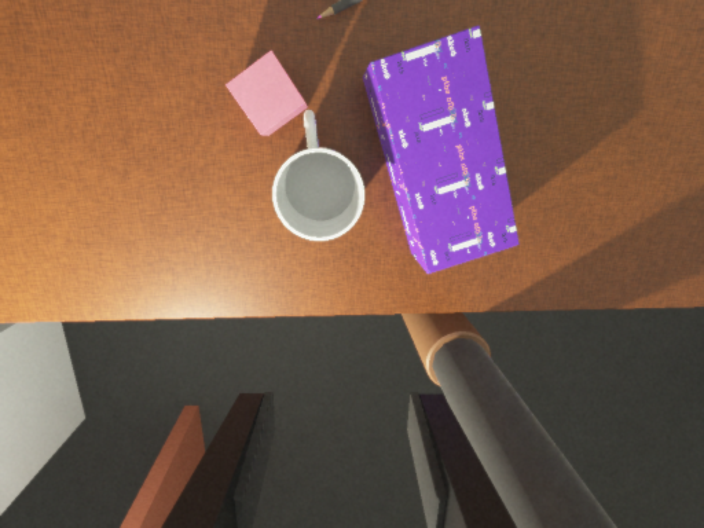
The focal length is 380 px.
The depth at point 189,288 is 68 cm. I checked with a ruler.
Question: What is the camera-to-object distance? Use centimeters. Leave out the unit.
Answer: 68

